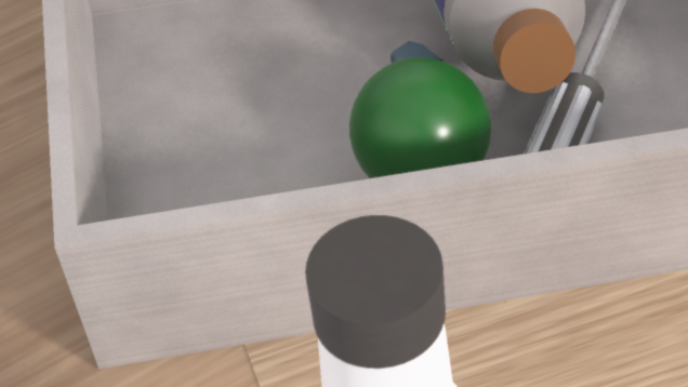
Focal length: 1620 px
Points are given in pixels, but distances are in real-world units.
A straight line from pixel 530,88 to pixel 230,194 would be 133 millimeters long.
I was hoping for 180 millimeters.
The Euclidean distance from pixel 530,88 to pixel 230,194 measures 133 millimeters.
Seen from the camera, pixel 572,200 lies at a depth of 588 millimeters.
